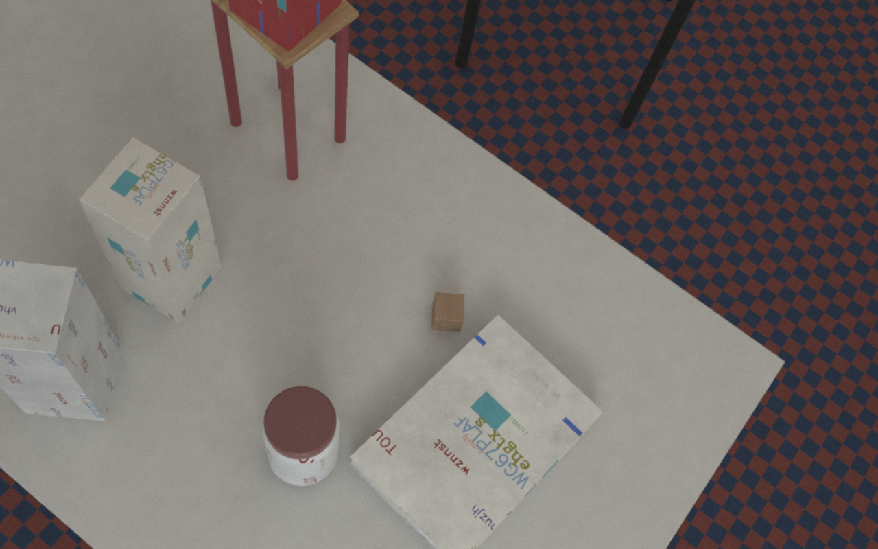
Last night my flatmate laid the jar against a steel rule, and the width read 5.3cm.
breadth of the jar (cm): 5.3
